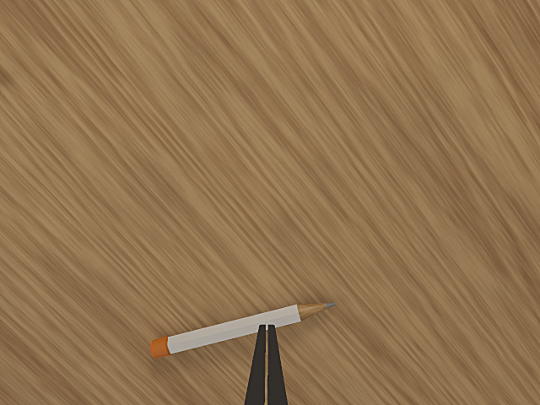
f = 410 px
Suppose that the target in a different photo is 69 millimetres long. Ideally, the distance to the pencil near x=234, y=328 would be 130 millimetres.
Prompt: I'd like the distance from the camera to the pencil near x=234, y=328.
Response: ~198 millimetres

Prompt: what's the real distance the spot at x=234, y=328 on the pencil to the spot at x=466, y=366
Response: ~123 millimetres

